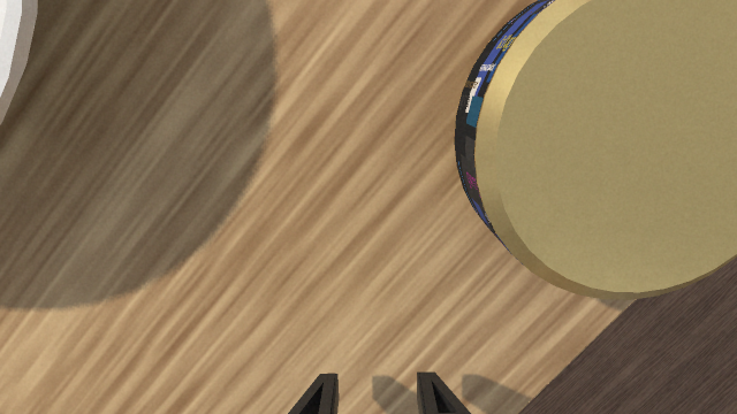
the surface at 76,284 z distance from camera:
6.5 inches
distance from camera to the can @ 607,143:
4.9 inches
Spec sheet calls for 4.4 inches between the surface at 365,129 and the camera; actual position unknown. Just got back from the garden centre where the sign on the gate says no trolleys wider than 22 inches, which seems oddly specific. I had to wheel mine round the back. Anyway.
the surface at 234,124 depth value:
6.1 inches
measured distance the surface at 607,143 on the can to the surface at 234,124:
4.1 inches
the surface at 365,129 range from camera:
6.2 inches
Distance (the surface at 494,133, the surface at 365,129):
1.8 inches
